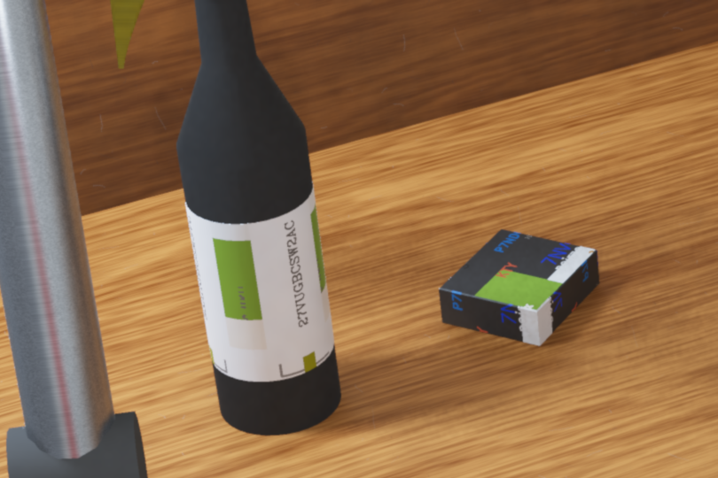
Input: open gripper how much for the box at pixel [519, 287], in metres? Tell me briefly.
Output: Close to 0.08 meters.
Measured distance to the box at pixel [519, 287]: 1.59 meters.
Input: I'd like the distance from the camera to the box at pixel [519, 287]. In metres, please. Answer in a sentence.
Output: The stated value is 1.59 meters.
